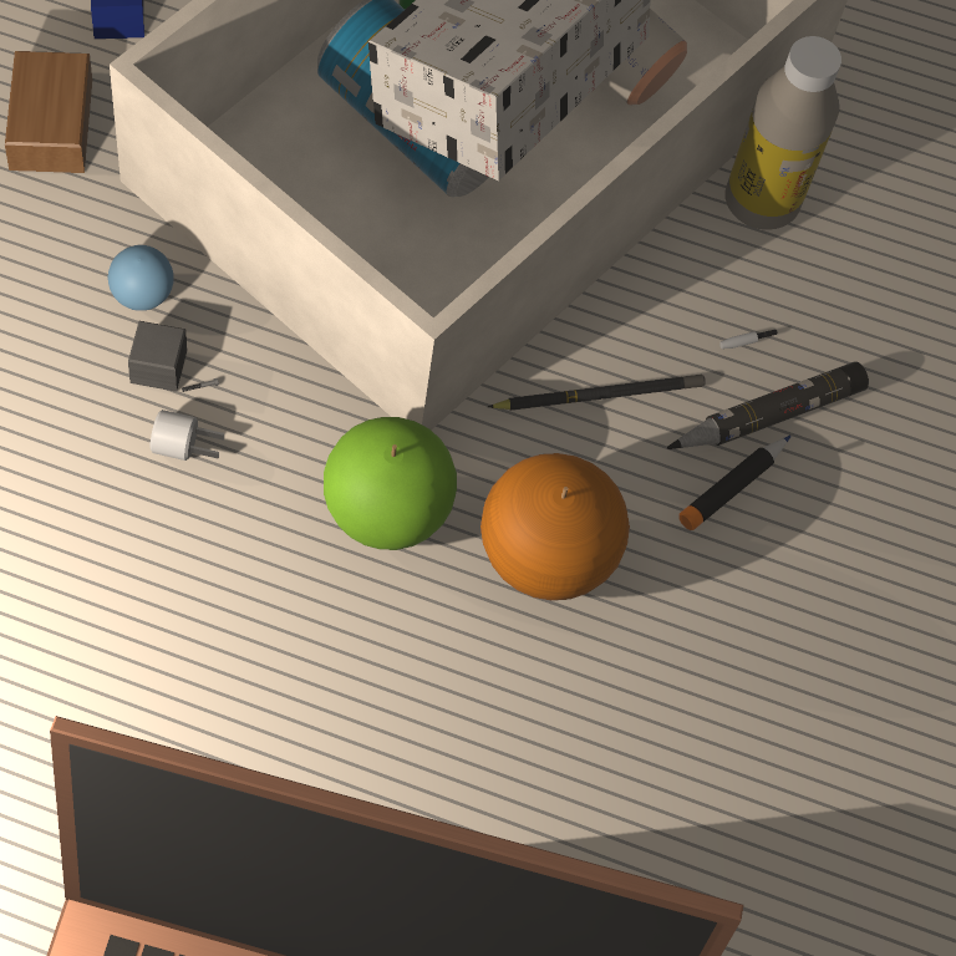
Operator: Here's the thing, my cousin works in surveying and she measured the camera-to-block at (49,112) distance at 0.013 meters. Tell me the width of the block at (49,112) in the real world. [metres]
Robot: 0.05 meters.
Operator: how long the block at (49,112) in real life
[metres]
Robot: 0.08 meters.
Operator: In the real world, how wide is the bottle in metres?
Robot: 0.05 meters.
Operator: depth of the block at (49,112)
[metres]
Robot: It looks closer to 1.36 meters, so I'd double-check that 0.013 meters.
